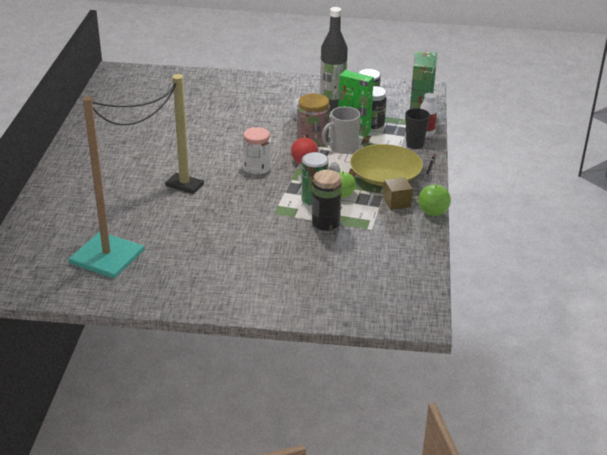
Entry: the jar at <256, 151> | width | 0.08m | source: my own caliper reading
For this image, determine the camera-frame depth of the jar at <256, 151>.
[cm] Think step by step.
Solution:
Actual span ≈ 8.0 cm (as stated)
Edges: (243, 151), (270, 151)
Apparent span = 270 − 243 = 27 px
Focal length ≈ 1000 px
Depth = focal length × actual span / apparent span = 1000 × 8.0 / 27 = 296.3 cm
